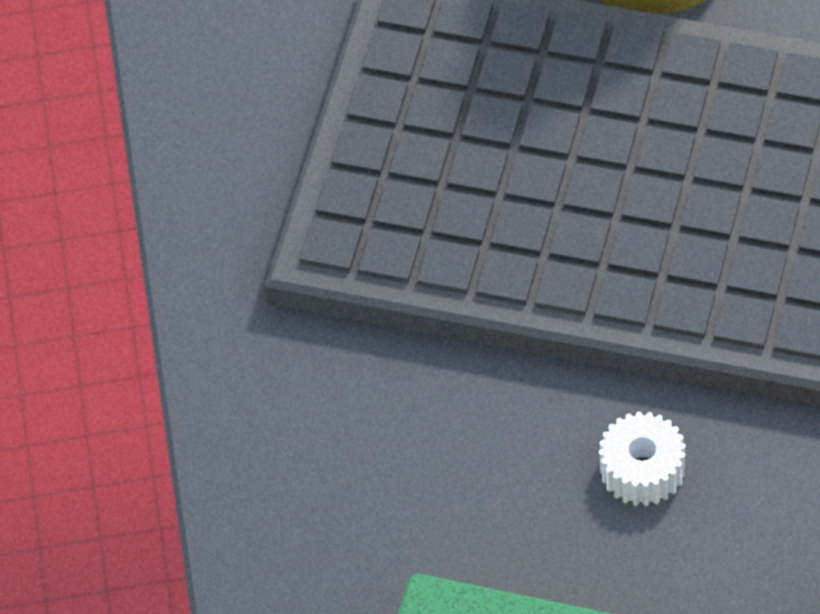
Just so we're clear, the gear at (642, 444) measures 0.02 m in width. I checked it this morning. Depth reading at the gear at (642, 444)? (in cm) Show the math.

Physical size = 2.0 cm (from the question)
Opposite edges: (600, 459), (684, 459)
Size in the image = 684 - 600 = 84 px
Focal length ≈ 4240 px
Distance from the camera = focal length · physical size / size in the image = 4240 · 2.0 / 84 = 101.0 cm
